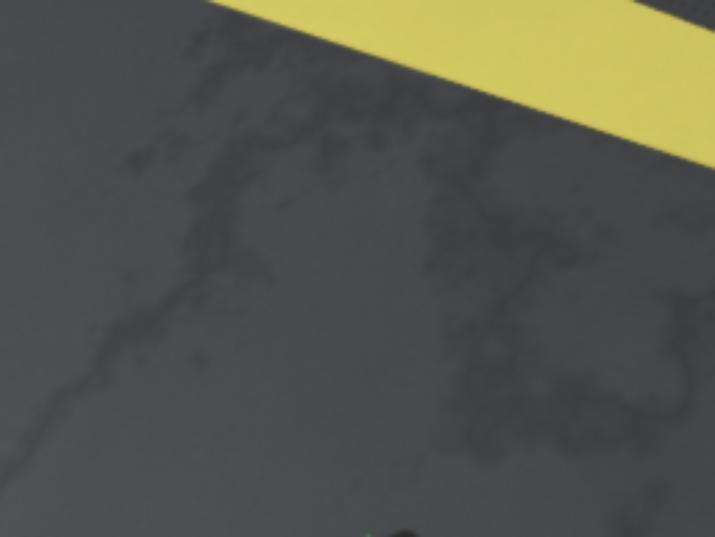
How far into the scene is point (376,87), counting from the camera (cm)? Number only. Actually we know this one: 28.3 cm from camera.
28.3
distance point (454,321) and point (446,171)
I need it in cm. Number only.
4.7
